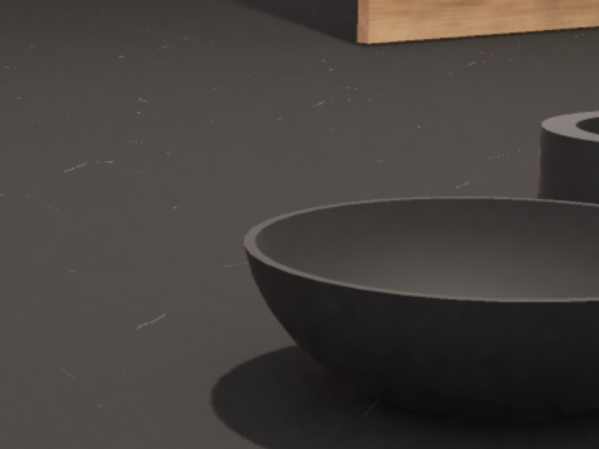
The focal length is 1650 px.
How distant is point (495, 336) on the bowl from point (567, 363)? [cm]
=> 2
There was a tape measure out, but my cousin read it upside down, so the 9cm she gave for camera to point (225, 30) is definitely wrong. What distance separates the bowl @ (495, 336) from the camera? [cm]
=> 38
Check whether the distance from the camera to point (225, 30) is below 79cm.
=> No.
